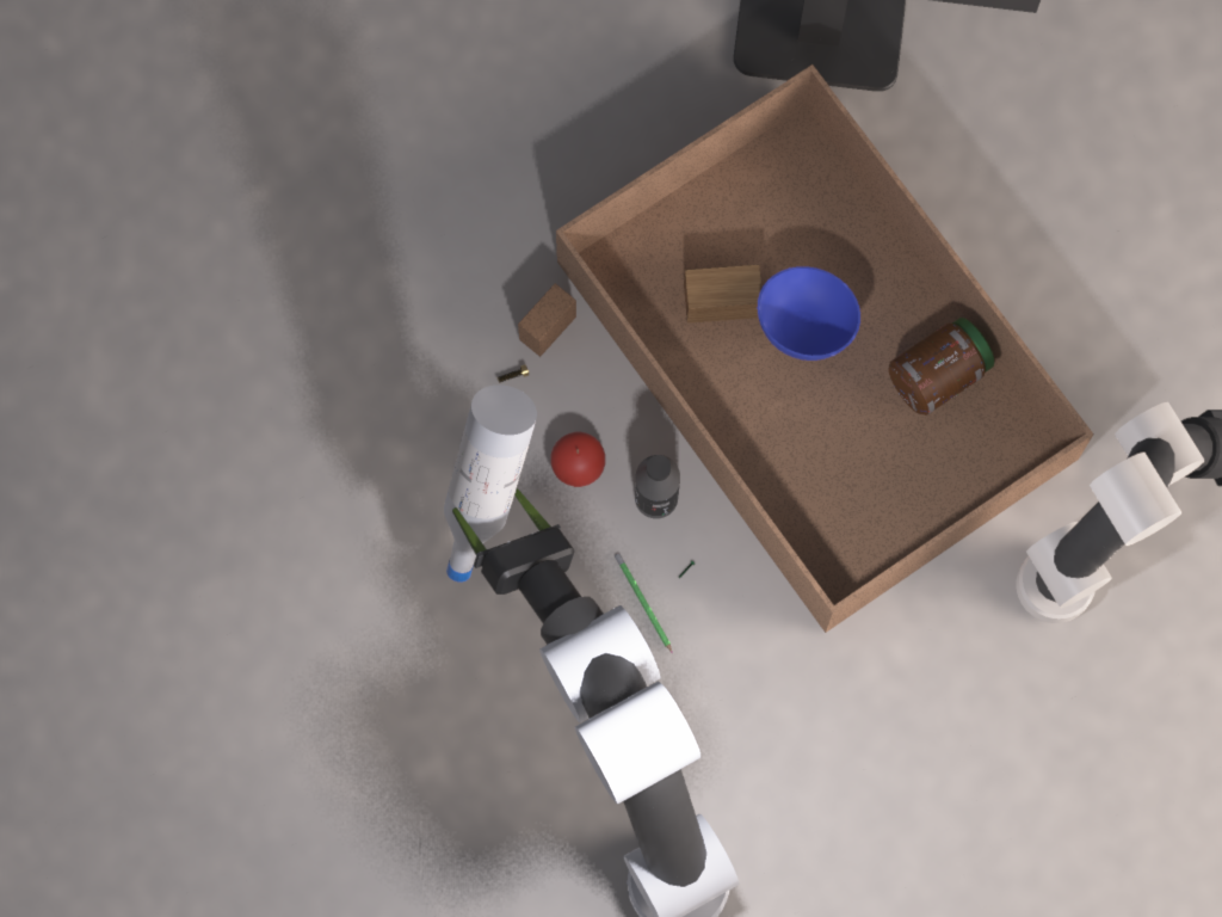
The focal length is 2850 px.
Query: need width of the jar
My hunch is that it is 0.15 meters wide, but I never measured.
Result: Approx. 0.08 meters
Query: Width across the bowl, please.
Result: Approx. 0.13 meters
